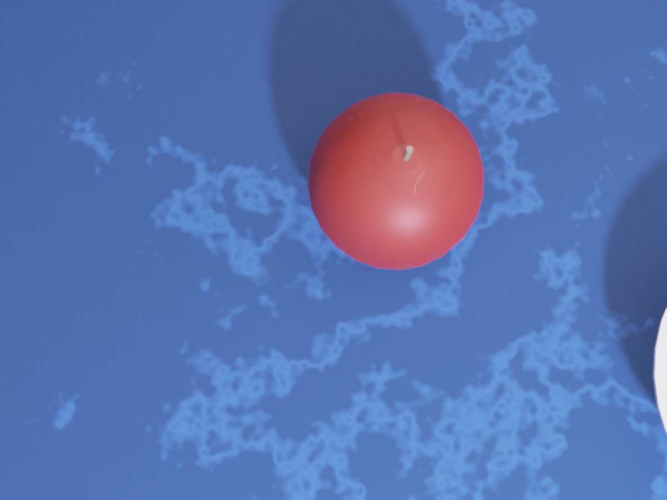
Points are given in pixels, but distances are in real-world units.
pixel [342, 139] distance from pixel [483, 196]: 9 cm.
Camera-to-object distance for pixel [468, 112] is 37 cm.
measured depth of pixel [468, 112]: 37 cm.
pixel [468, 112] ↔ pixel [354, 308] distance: 11 cm.
